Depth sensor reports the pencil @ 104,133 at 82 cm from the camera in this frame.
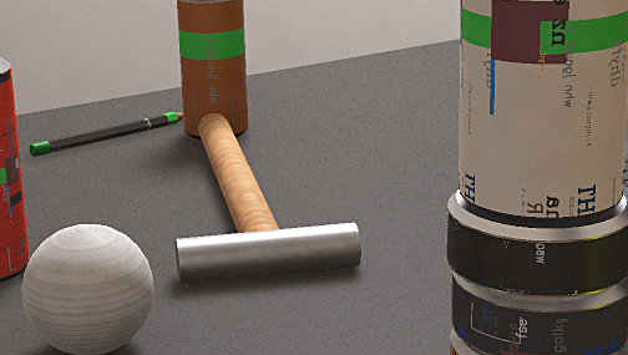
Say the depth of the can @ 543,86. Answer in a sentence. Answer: That's 43.2 cm.
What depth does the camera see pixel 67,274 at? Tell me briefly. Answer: 51.5 cm from the camera.
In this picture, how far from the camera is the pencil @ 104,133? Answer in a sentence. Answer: I'll go with the given 82 cm.
